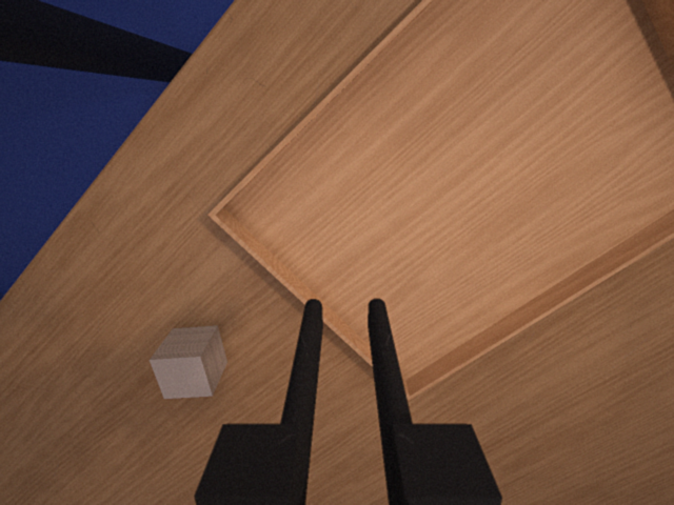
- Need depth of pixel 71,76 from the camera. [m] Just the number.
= 1.051
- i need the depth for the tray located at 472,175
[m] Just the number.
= 0.257
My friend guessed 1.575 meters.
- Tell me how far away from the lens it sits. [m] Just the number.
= 0.257
